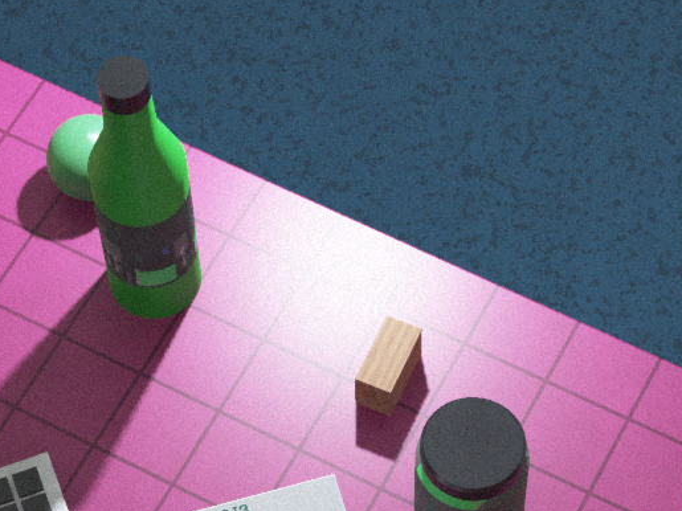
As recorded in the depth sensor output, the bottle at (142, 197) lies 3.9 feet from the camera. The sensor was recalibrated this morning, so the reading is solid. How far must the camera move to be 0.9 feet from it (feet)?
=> 3 feet
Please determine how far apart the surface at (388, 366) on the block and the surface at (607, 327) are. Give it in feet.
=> 2.6 feet
